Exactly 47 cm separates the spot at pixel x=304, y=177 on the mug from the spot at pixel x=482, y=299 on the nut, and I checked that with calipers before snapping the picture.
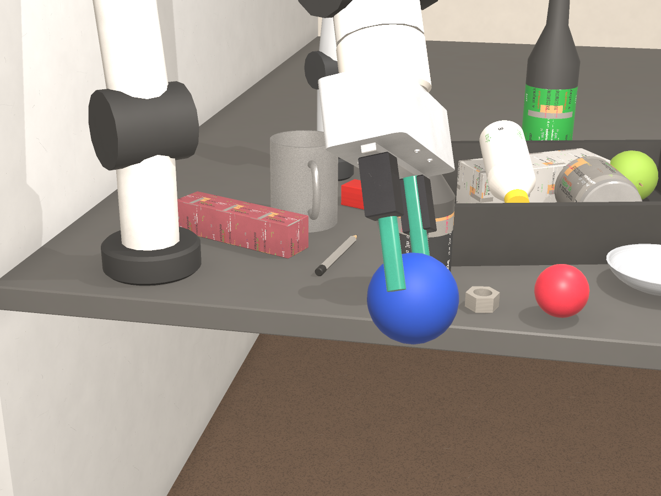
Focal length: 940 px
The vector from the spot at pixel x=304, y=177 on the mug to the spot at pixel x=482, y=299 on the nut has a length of 47 cm.
